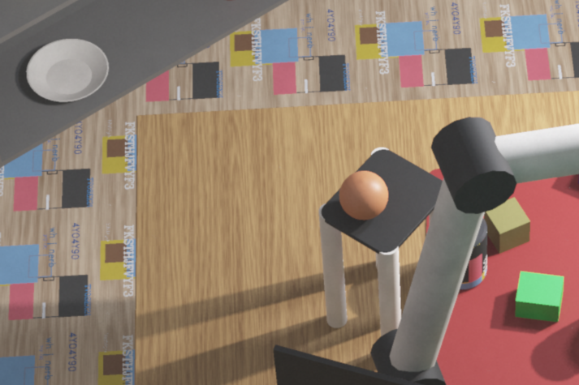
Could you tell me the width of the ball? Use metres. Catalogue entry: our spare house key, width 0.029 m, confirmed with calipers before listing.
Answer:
0.06
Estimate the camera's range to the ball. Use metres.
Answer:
3.39
